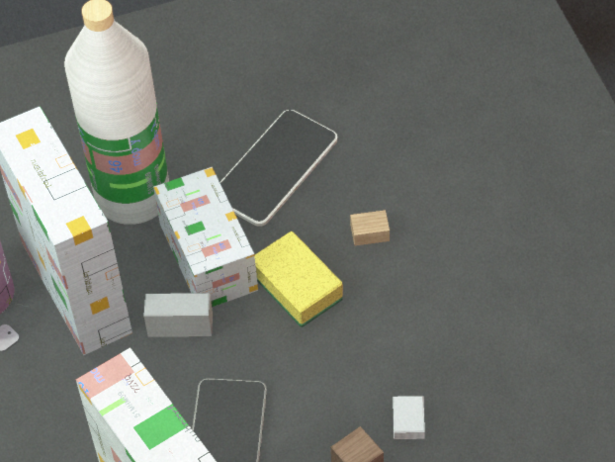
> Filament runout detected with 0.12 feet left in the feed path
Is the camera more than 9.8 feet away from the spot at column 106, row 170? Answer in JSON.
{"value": false}
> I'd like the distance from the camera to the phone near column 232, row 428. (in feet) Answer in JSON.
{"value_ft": 6.1}
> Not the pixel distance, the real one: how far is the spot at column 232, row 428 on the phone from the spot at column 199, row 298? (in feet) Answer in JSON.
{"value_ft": 0.5}
